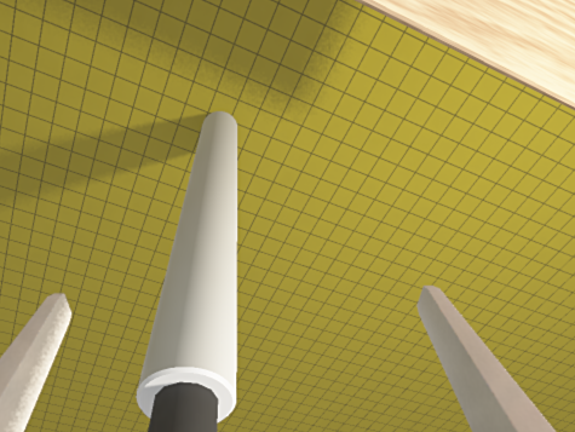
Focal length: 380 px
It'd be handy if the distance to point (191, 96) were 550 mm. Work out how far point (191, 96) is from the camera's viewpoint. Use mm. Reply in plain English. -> Approximately 901 millimetres.
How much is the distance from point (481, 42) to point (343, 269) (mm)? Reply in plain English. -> Roughly 1064 millimetres.
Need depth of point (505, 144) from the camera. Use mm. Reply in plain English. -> About 1077 millimetres.
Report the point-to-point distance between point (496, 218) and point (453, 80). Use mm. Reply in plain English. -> About 471 millimetres.
